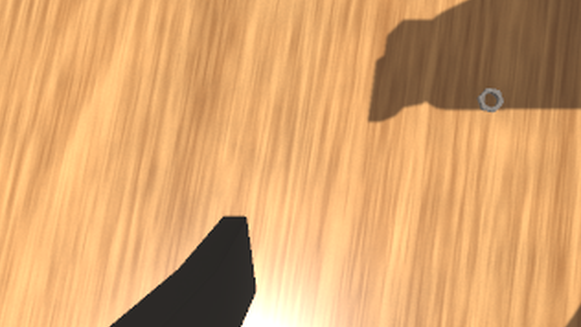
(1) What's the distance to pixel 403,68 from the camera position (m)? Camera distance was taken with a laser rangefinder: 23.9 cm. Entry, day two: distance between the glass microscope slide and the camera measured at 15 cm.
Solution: 0.239 metres
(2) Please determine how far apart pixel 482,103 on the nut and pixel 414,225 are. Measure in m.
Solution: about 0.077 metres
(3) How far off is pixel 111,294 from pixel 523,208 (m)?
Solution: about 0.23 metres
